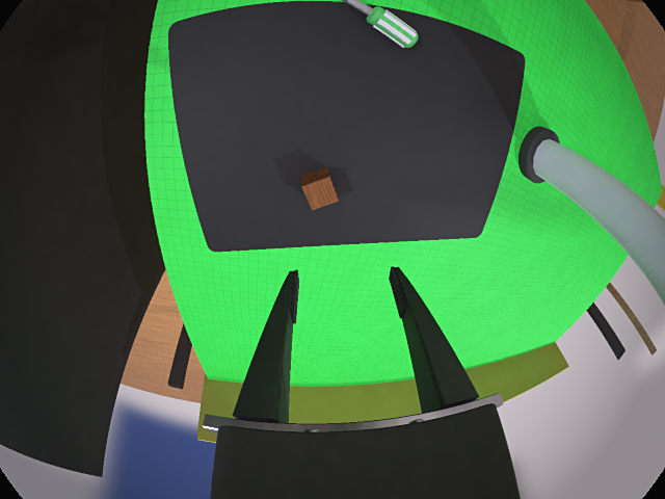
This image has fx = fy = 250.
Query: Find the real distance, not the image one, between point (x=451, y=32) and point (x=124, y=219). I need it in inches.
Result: ~32.7 in
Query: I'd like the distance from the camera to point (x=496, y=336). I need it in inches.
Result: ~25.3 in
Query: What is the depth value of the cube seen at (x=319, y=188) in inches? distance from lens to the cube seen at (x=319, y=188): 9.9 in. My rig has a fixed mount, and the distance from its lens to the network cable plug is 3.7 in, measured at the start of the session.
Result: 9.9 in
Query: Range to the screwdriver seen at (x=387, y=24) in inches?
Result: ~6.2 in
